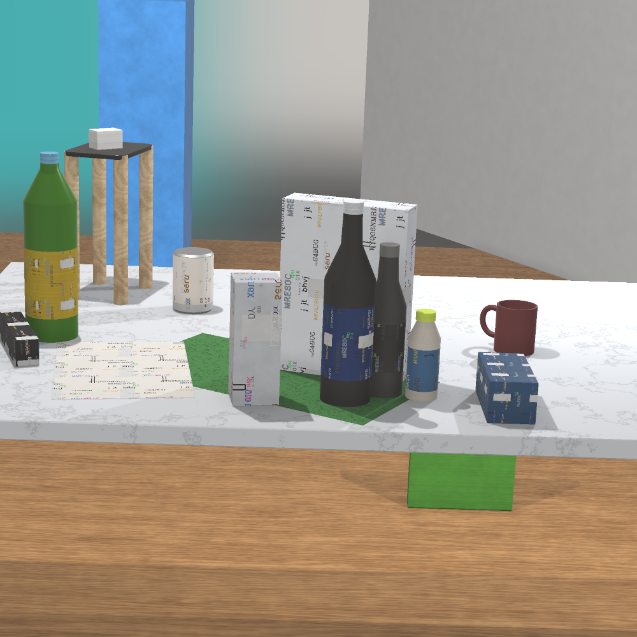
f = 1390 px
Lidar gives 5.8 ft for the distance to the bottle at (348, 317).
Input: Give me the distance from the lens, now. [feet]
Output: 5.8
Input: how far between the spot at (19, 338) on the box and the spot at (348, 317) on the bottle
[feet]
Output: 1.6
